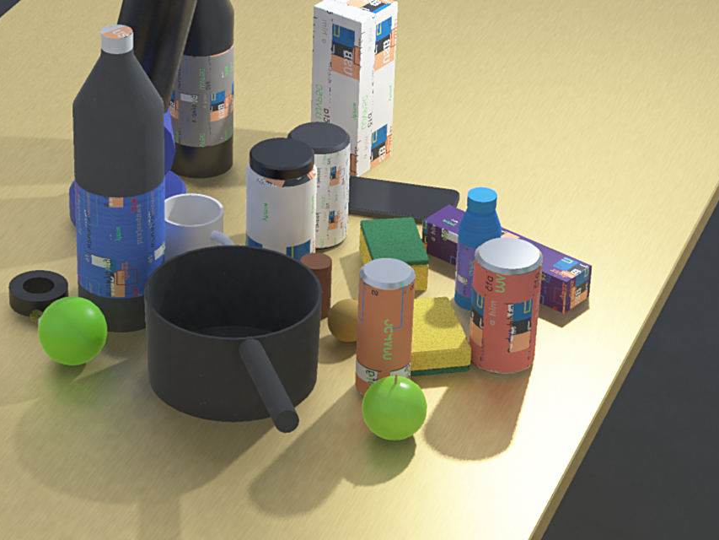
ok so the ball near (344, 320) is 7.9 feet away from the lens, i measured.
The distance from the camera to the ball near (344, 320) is 7.9 feet.
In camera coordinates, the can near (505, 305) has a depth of 7.7 feet.
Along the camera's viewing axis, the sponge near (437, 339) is 7.9 feet out.
